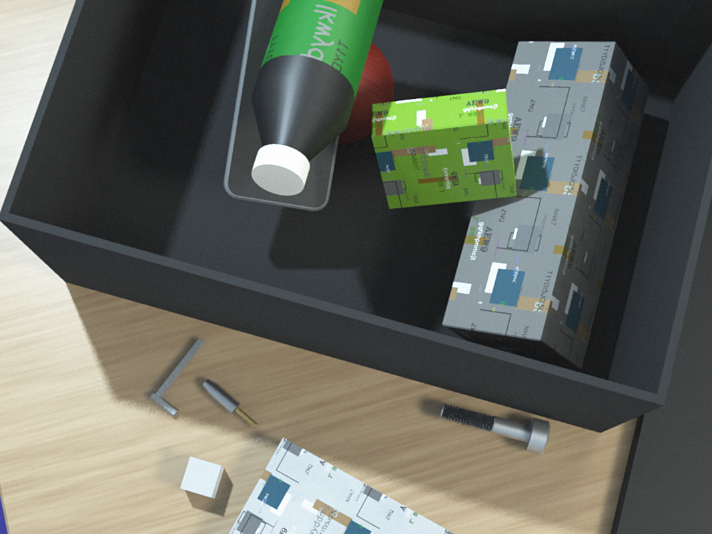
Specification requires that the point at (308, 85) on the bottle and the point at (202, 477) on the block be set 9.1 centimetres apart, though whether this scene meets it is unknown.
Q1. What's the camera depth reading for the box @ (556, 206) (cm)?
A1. Around 77.2 centimetres.

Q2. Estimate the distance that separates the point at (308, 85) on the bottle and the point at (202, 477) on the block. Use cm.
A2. Estimated: 27.6 centimetres.

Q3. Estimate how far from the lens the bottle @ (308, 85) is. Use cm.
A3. The bottle @ (308, 85) sits about 68.1 centimetres away.

